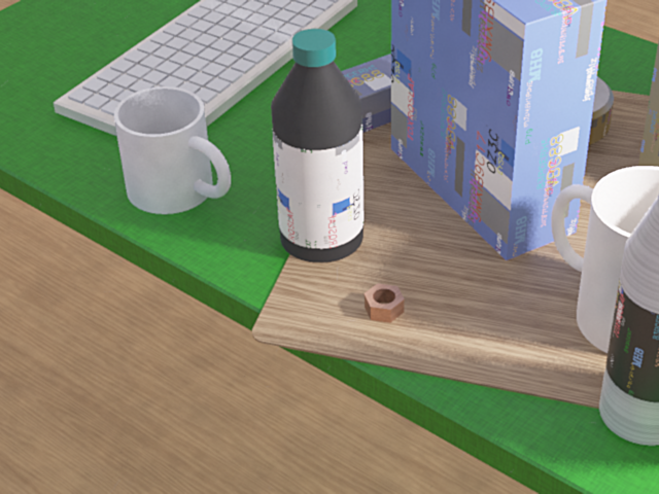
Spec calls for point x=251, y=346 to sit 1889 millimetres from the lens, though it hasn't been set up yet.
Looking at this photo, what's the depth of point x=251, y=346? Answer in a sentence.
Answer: That's 2051 millimetres.
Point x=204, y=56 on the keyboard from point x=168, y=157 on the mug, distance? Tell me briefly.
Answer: ~216 millimetres
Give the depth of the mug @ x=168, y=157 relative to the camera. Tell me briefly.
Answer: 972 millimetres, roughly.
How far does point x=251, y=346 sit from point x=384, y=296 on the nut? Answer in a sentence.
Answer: That's roughly 1158 millimetres.
